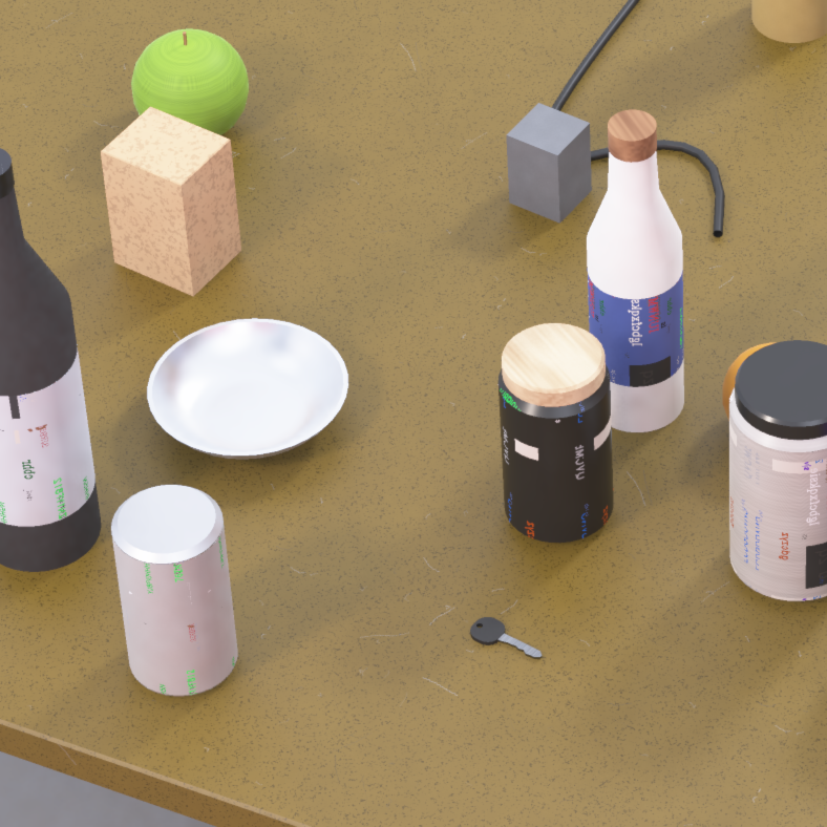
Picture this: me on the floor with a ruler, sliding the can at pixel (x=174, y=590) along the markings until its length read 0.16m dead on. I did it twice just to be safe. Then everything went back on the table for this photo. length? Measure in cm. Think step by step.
Actual size = 16.0 cm (your figure)
There's nothing to calculate: the length is 16.0 cm.
